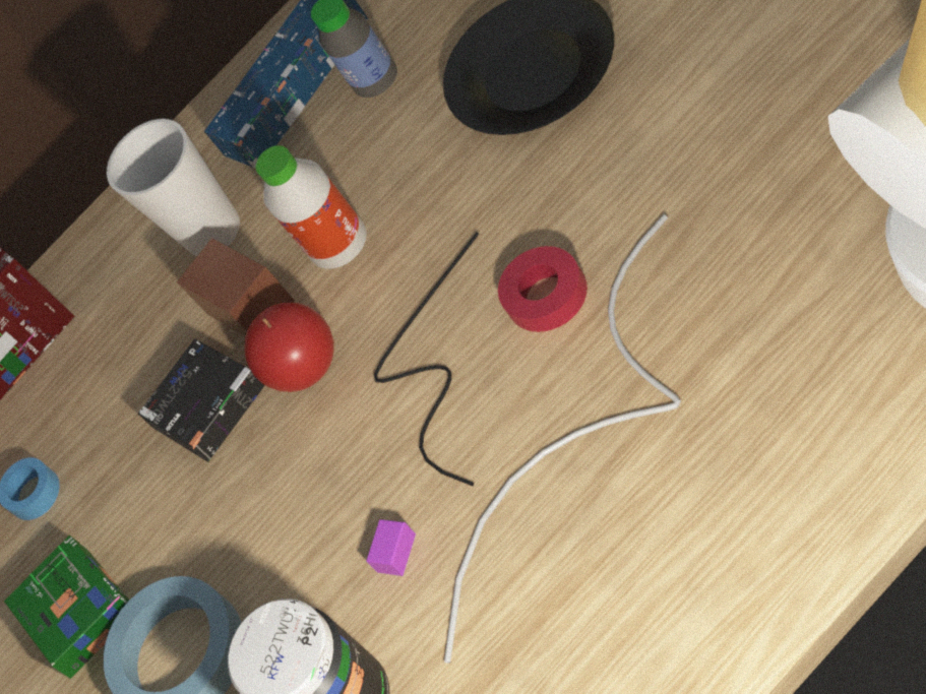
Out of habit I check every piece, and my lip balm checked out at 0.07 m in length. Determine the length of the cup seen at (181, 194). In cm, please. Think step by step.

Distance from the camera ≈ 155.2 cm
Edges: (130, 131), (204, 246)
Span in pixels = √((204 - 130)² + (246 - 131)²) = 137 px
Focal length ≈ 1830 px
Real span = distance from the camera × span in pixels / focal length = 155.2 × 137 / 1830 = 11.6 cm
